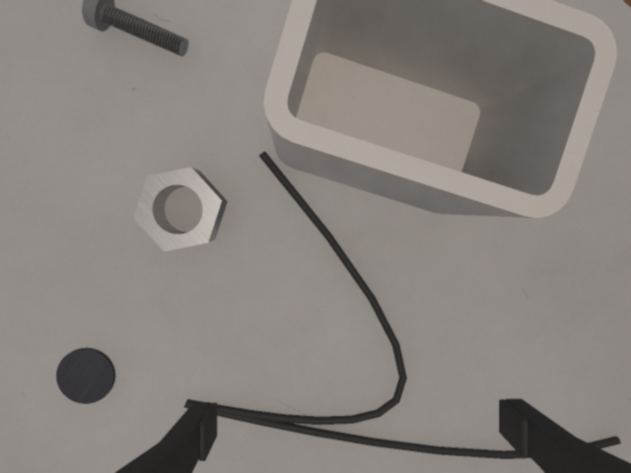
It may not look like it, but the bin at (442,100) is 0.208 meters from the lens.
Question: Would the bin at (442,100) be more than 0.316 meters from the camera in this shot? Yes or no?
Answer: no

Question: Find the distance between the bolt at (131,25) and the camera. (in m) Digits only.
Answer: 0.189

